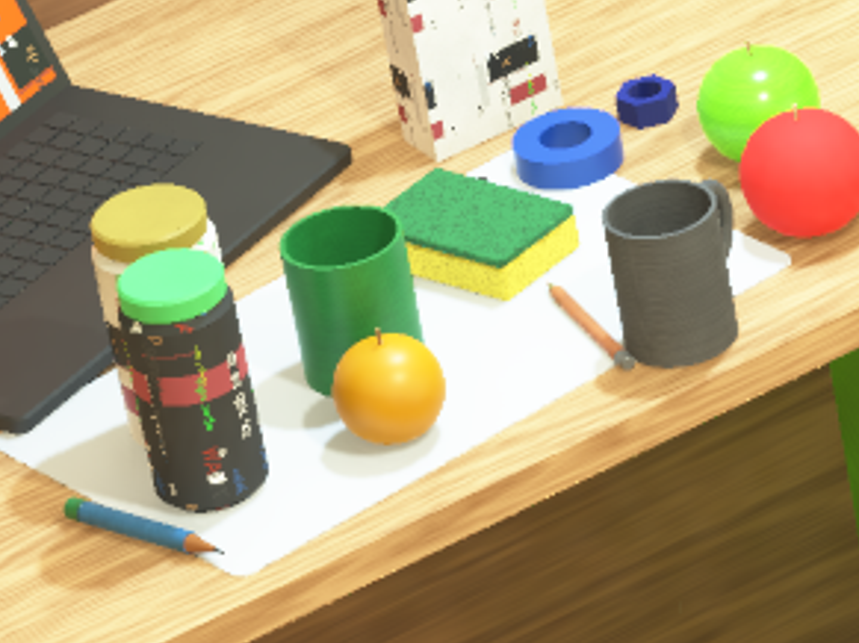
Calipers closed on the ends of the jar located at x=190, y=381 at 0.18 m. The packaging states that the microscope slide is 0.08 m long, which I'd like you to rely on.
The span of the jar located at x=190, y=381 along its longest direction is 0.18 m.
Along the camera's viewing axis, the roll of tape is 6.39 m out.
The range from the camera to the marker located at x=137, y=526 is 6.07 m.
